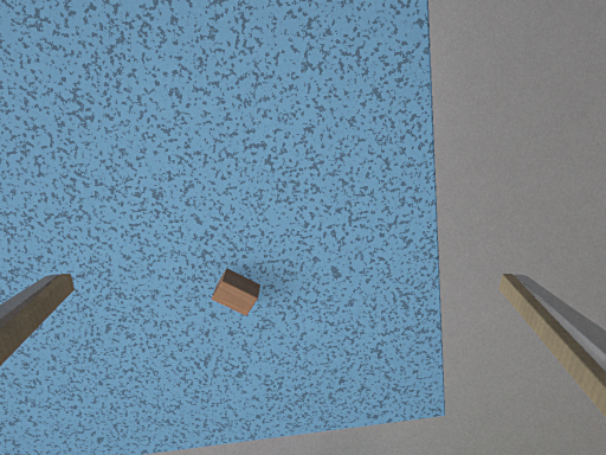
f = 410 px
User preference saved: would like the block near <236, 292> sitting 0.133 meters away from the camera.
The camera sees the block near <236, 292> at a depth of 0.388 meters.
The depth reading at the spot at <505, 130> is 1.071 meters.
